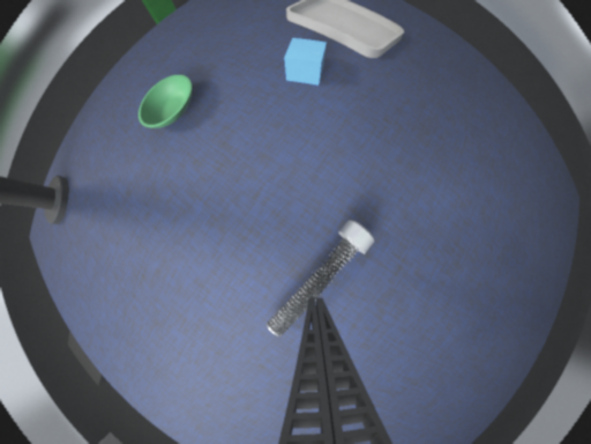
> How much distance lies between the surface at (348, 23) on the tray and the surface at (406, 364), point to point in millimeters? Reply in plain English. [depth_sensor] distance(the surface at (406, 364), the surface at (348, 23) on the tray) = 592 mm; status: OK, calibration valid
A string stretched from the surface at (348, 23) on the tray to the surface at (406, 364) would measure 592 millimetres.
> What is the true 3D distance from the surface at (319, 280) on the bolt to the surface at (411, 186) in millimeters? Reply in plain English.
The straight-line distance between the surface at (319, 280) on the bolt and the surface at (411, 186) is 171 millimetres.
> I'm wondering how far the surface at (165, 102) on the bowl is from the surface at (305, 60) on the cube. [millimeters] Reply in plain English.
The segment joining the surface at (305, 60) on the cube and the surface at (165, 102) on the bowl has a length of 232 millimetres.
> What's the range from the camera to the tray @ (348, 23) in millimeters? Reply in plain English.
The range from the camera to the tray @ (348, 23) is 279 millimetres.
